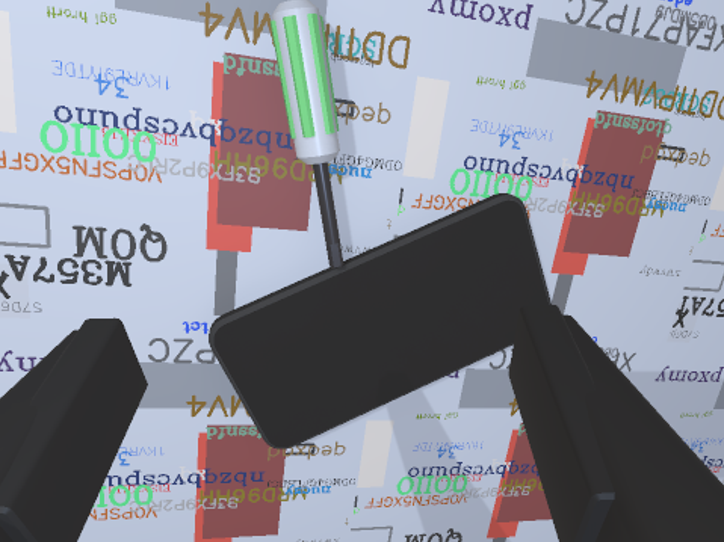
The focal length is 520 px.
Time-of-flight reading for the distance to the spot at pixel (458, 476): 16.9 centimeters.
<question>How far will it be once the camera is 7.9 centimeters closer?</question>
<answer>9 centimeters</answer>
